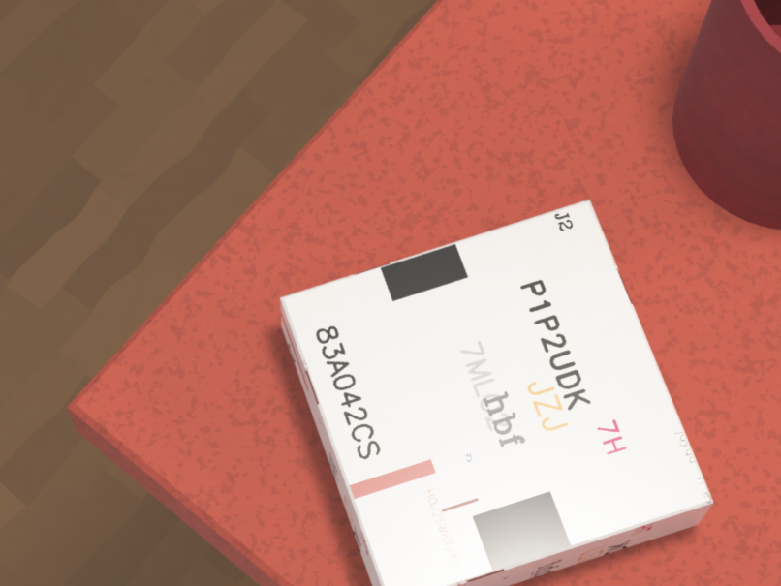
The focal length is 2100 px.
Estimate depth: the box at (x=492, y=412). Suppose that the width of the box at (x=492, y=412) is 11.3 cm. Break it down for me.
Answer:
Physical size = 11.3 cm (your figure)
Endpoints: (329, 462), (653, 358)
Apparent size = √((653 − 329)² + (462 − 358)²) = 340 px
Distance = focal length × physical size ÷ apparent size = 2100 × 11.3 ÷ 340 = 69.8 cm
